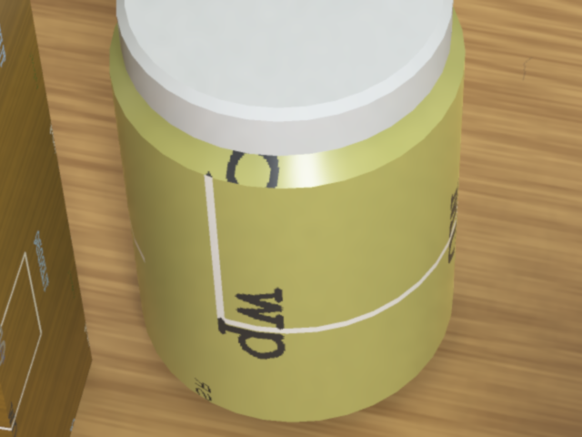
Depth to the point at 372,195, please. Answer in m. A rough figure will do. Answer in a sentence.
That's 0.47 m.

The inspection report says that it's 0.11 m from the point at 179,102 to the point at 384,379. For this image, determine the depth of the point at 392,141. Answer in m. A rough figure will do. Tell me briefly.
0.48 m from the camera.

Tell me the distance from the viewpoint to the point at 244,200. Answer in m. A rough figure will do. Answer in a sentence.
That's 0.48 m.

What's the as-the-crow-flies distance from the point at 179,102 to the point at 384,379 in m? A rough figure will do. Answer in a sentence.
It's 0.11 m.

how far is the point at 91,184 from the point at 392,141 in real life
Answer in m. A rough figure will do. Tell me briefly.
Straight line: 0.15 m.

